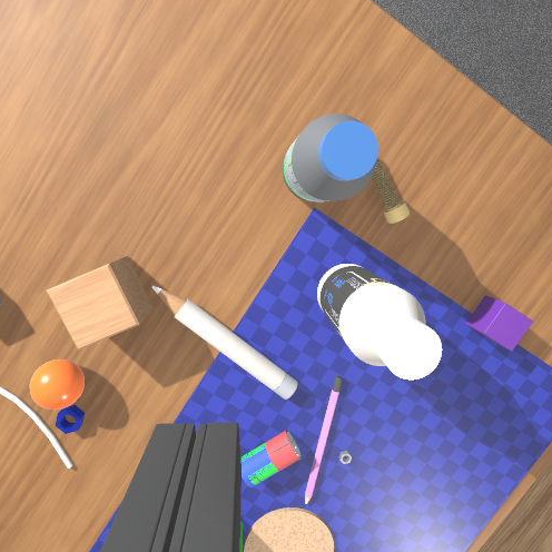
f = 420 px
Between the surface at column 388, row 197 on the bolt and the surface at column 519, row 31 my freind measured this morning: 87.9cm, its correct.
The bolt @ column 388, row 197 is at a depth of 28.8cm.
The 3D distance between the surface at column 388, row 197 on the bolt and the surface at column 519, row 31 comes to 87.9cm.
